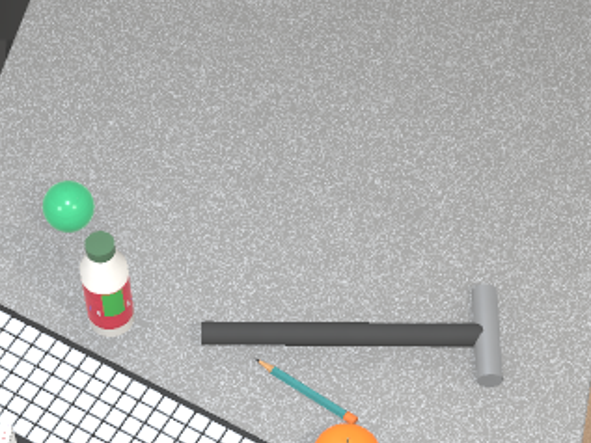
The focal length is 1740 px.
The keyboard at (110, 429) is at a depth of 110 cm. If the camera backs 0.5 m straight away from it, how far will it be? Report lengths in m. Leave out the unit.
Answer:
1.6
